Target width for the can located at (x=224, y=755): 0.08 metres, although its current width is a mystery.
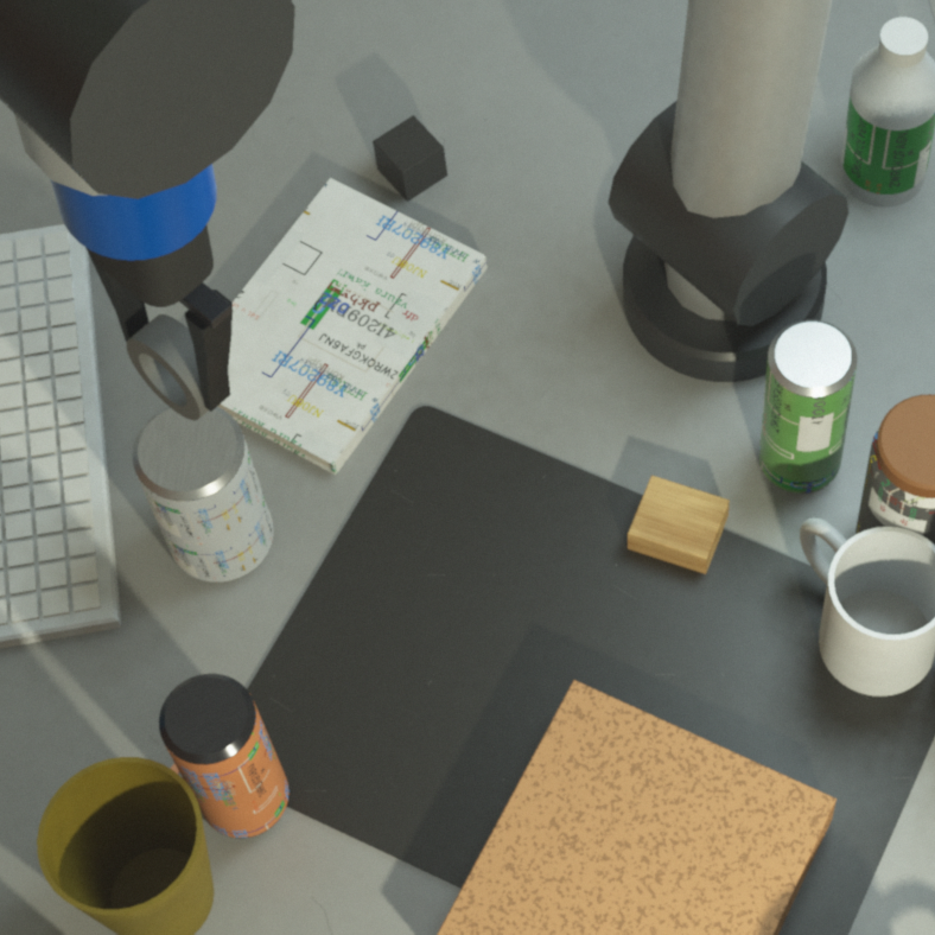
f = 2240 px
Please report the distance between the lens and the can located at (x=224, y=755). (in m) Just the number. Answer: 1.21
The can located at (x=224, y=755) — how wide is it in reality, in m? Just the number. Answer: 0.05
